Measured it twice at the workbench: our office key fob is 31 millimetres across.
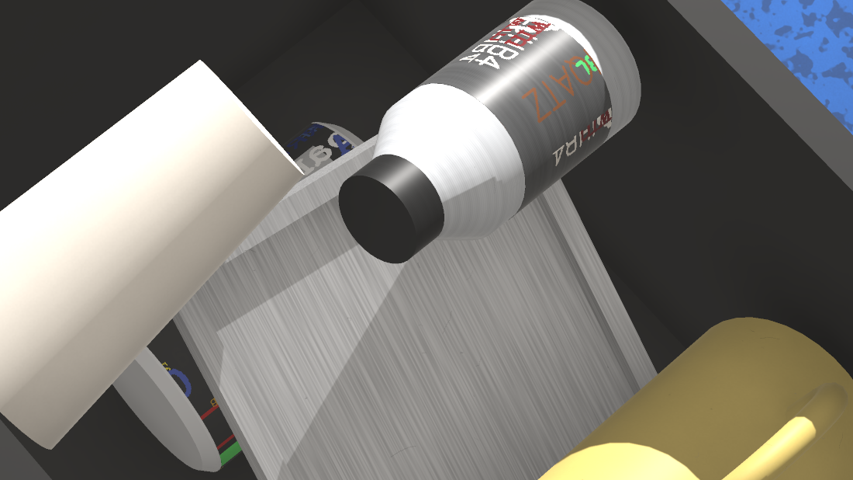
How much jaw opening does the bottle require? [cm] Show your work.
Distance from the camera ≈ 103.6 cm
Endpoints: (437, 72), (535, 198)
Size in pixels = √((535 - 437)² + (198 - 72)²) = 160 px
Focal length ≈ 3450 px
Physical size = distance from the camera × size in pixels / focal length = 103.6 × 160 / 3450 = 4.8 cm
